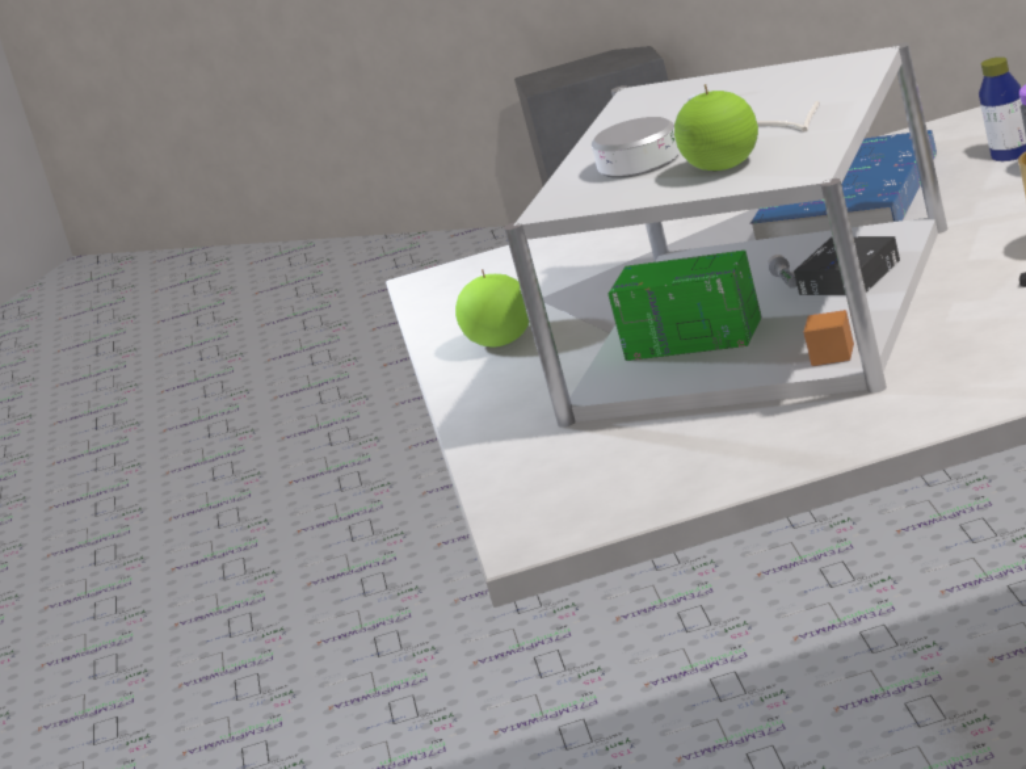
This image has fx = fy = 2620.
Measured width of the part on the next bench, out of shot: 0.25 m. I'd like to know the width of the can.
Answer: 0.08 m
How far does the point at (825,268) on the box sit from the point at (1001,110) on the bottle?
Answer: 0.4 m
